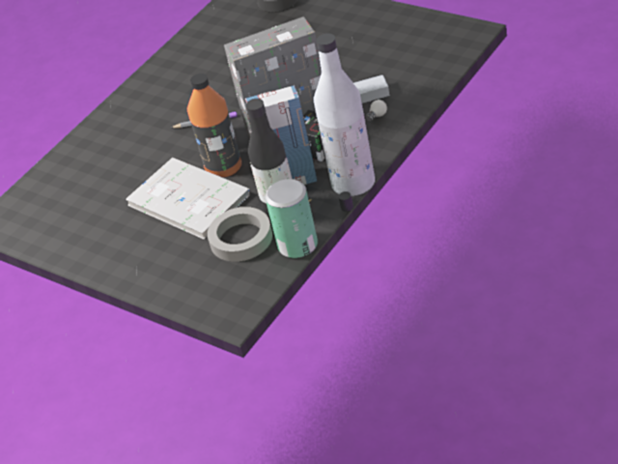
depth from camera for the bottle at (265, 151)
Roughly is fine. I'd estimate 2.1 meters.
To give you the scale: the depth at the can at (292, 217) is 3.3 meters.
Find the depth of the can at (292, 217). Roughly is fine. I'll go with the given 3.3 meters.
